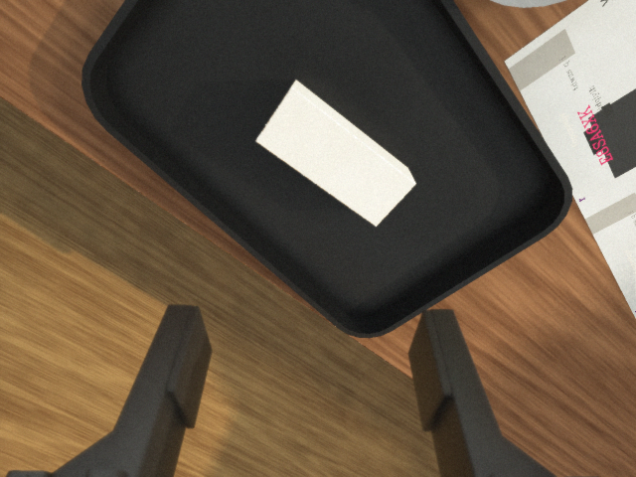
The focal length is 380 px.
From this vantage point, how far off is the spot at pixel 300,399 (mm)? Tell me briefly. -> That's 489mm.
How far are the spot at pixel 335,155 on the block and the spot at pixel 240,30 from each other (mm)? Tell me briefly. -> Straight line: 72mm.
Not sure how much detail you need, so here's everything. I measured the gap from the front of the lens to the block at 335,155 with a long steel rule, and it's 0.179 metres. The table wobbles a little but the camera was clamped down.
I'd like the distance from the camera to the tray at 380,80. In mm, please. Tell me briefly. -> 185mm.
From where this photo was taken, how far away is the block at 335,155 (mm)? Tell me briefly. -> 179mm, going by the figure you gave.
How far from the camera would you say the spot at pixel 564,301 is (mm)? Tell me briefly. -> Depth: 250mm.
